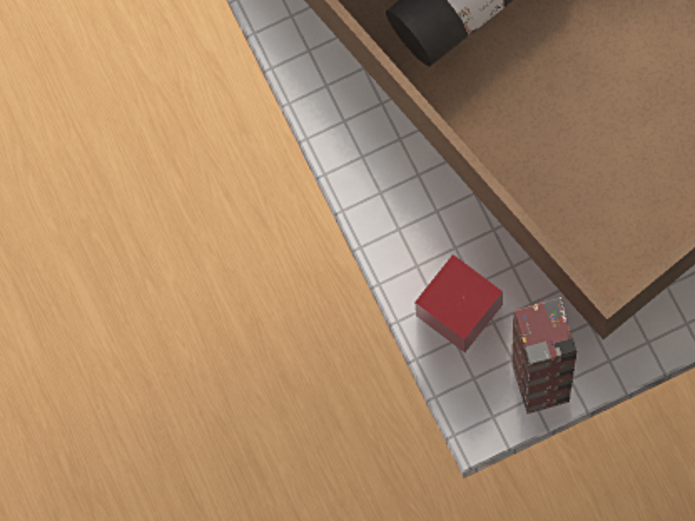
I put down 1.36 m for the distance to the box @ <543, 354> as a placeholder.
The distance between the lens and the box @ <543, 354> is 1.89 m.
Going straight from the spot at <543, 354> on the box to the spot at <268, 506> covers 1.16 m.
